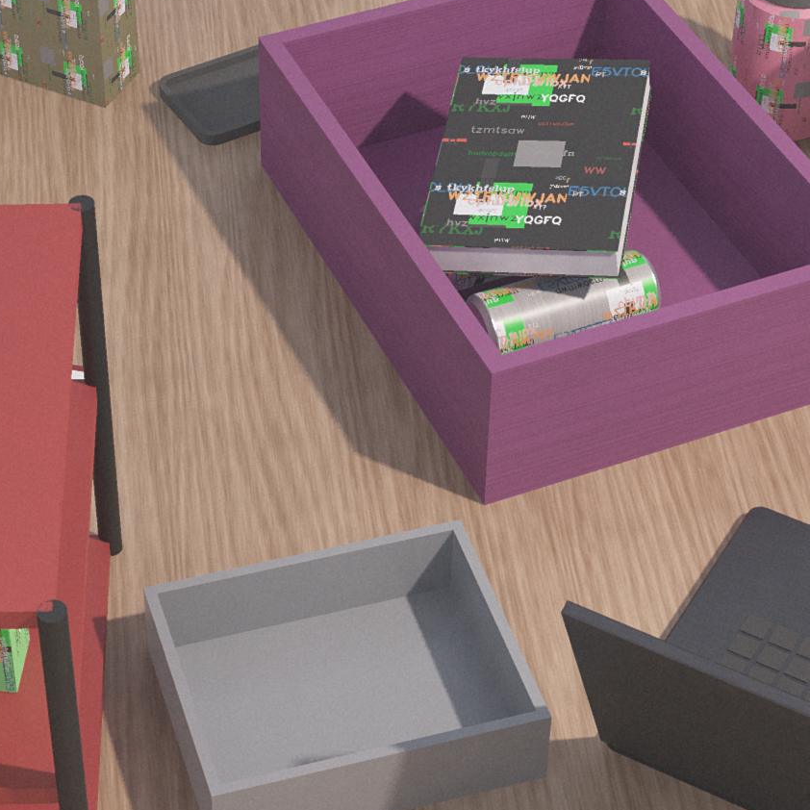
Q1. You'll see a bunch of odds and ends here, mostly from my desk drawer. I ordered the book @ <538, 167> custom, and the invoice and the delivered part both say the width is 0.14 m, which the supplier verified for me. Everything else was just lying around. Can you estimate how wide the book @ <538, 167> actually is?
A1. 0.14 m.

